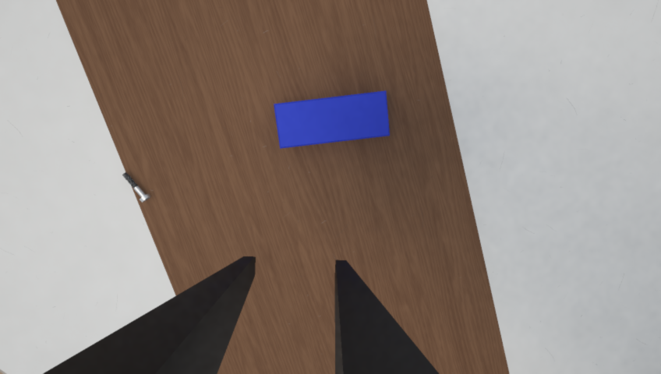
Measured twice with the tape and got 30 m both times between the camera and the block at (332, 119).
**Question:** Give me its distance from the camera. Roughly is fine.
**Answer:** 30 m can't be right. It looks like about 30 centimeters.

